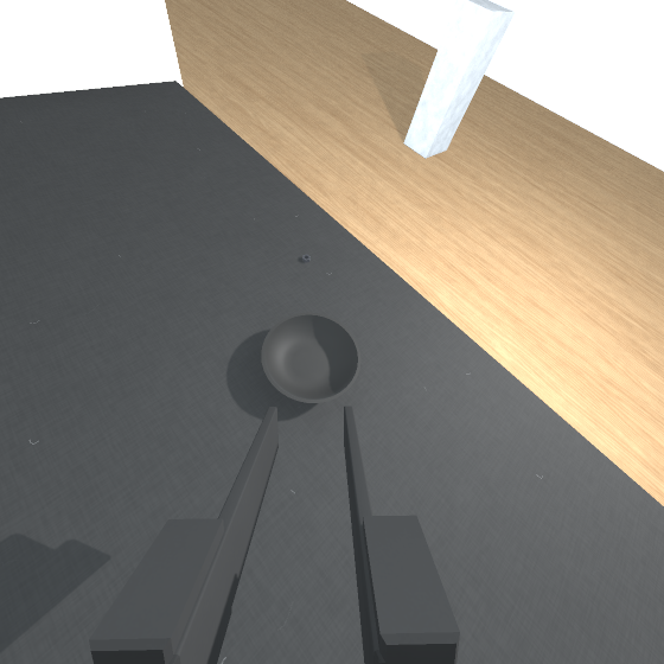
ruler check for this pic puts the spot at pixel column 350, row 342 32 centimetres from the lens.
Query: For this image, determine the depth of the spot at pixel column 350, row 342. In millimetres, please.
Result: 320 millimetres, as you mentioned.
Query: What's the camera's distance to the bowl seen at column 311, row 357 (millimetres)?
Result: 322 millimetres from the camera.
